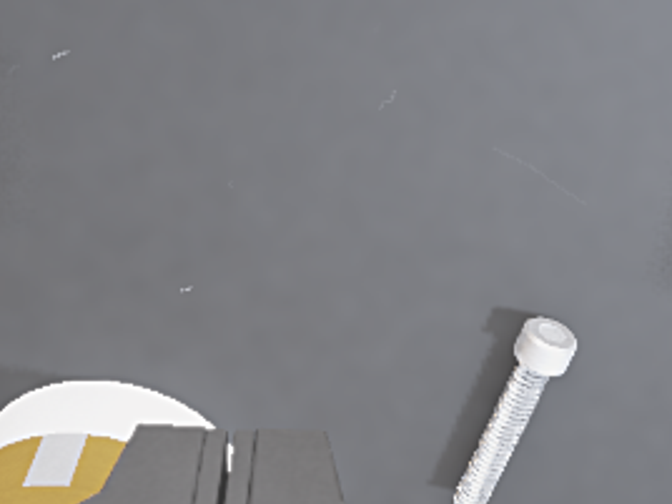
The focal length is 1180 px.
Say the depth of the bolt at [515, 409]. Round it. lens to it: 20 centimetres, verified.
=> 20 centimetres
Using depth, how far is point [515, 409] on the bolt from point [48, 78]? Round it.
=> 9 centimetres
